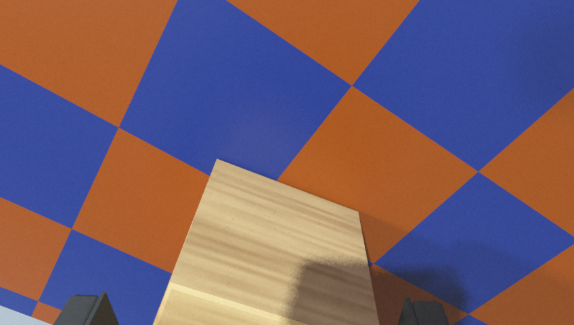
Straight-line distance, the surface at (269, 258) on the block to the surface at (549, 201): 10 cm.
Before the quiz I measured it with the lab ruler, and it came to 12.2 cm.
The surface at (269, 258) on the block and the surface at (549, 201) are 12.2 cm apart.
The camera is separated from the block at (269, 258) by 11.9 cm.
